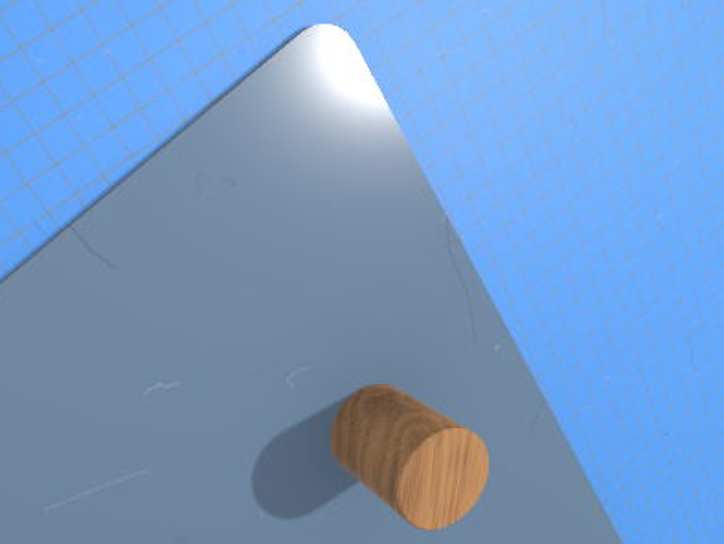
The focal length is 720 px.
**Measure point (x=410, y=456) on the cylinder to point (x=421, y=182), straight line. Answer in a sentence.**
A string stretched from point (x=410, y=456) on the cylinder to point (x=421, y=182) would measure 8.5cm.

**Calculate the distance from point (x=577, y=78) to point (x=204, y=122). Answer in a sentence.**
Point (x=577, y=78) and point (x=204, y=122) are 13.3cm apart.

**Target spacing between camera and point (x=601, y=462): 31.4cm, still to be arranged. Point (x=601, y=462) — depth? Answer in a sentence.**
Seen from the camera, point (x=601, y=462) lies at a depth of 31.3cm.

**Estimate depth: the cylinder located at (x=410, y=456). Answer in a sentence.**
Relative to the camera, the cylinder located at (x=410, y=456) sits at a depth of 20.1cm.

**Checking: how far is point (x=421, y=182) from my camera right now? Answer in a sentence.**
In camera coordinates, point (x=421, y=182) has a depth of 23.3cm.

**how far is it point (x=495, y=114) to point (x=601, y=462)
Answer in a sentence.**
The Euclidean distance from point (x=495, y=114) to point (x=601, y=462) measures 15.6cm.

